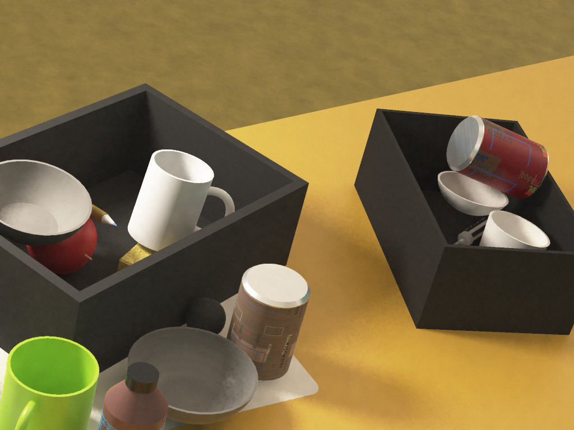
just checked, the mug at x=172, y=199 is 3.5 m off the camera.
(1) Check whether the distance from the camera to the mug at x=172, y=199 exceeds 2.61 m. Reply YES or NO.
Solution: YES
